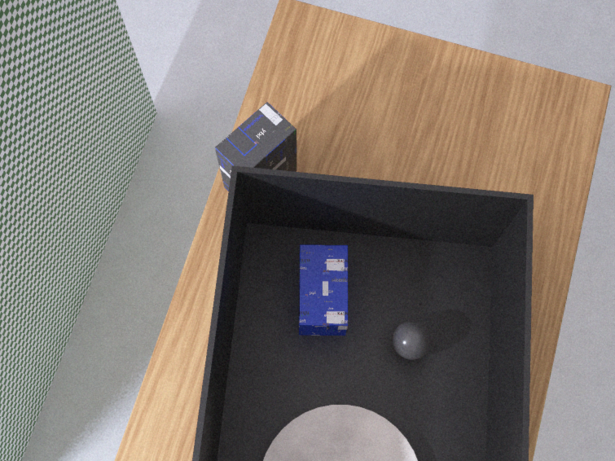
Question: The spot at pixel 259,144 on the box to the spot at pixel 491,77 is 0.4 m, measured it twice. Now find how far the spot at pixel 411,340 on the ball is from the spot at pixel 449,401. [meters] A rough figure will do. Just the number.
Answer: 0.1

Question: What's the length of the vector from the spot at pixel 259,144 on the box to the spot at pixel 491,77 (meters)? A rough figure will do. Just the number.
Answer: 0.4

